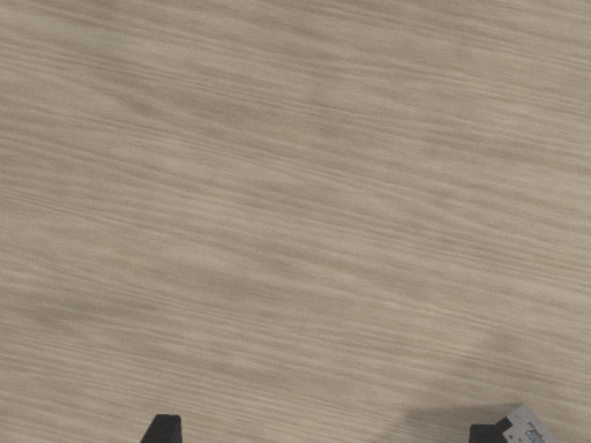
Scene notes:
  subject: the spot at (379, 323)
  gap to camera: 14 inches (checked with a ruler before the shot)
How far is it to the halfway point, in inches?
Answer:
7 inches.
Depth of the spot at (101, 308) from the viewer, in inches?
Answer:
~14.5 inches.
